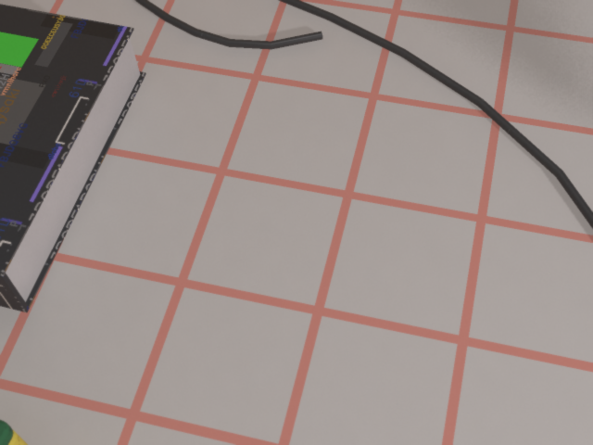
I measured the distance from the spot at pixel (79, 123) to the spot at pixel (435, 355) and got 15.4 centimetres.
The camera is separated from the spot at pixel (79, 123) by 30.5 centimetres.
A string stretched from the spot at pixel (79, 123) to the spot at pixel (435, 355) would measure 15.4 centimetres.
